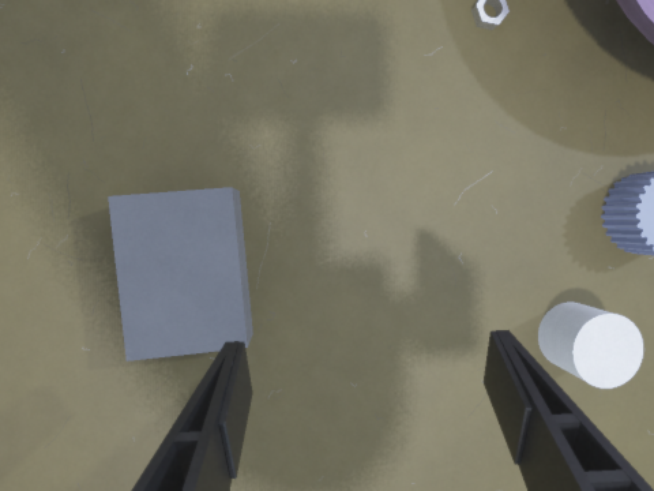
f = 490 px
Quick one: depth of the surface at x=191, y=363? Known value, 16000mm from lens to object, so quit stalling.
I think there's been a mix-up: it looks like 211mm, not 16000mm.
